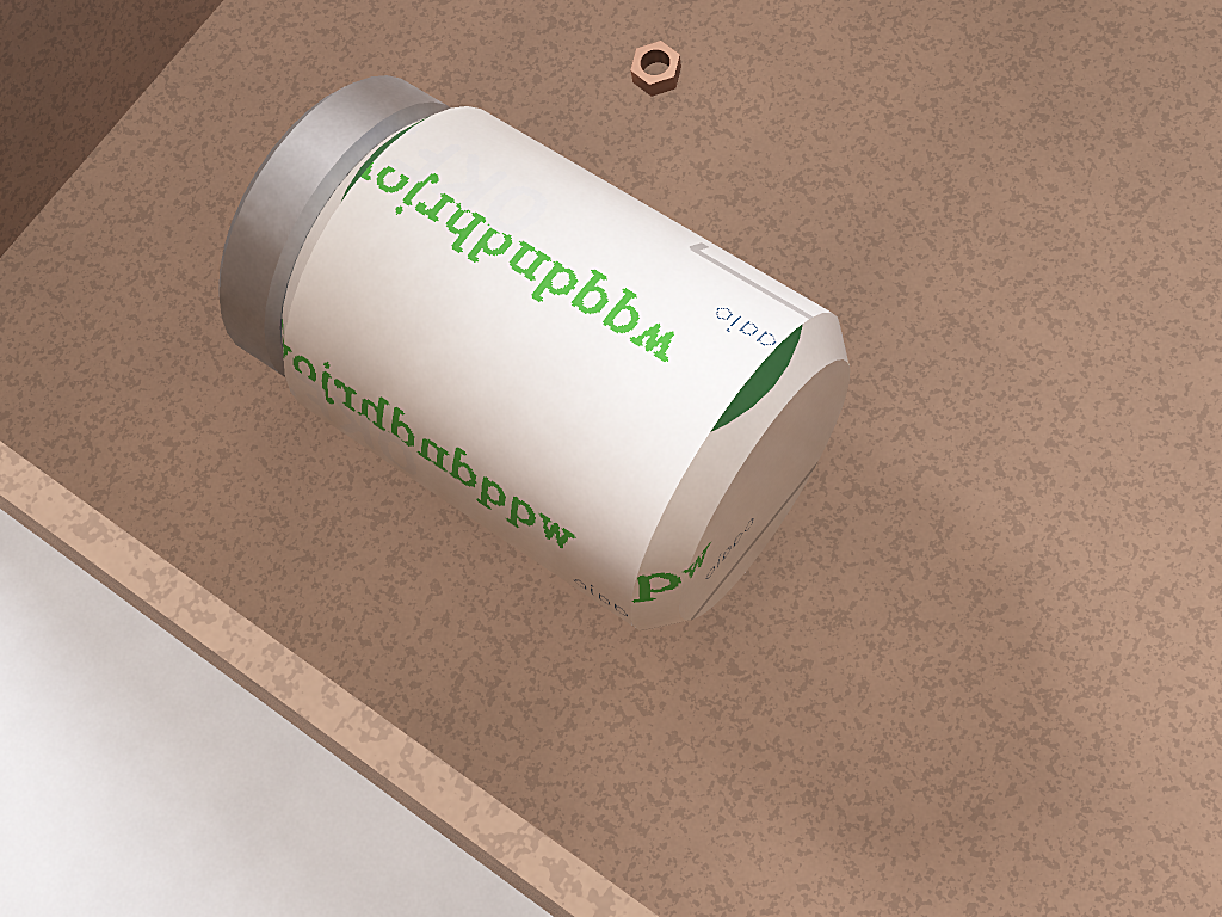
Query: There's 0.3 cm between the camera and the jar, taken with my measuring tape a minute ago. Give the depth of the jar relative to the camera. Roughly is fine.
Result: That 0.3 cm doesn't fit this picture. I'd estimate 0.3 m.
